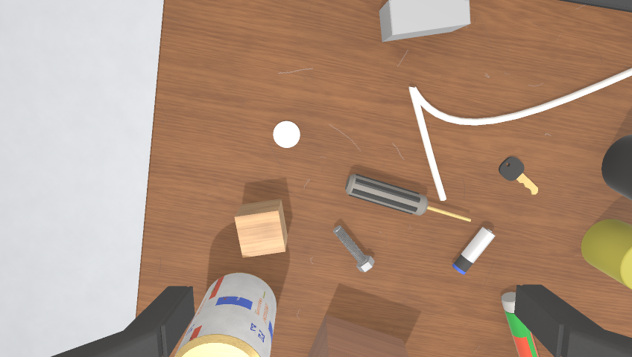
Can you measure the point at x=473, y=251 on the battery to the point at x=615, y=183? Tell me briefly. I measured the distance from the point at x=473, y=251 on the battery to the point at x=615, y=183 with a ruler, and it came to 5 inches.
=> I get 5 inches.
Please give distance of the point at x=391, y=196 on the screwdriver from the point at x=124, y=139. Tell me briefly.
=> Straight line: 31 inches.
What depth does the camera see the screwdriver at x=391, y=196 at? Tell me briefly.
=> Depth: 12 inches.
